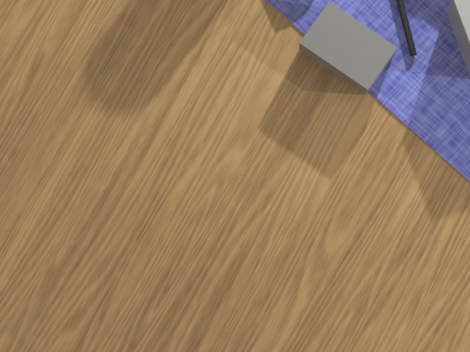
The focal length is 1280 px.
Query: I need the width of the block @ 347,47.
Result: 0.05 meters
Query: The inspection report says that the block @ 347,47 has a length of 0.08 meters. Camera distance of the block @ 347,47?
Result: 1.23 meters
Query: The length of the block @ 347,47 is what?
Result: 0.08 meters
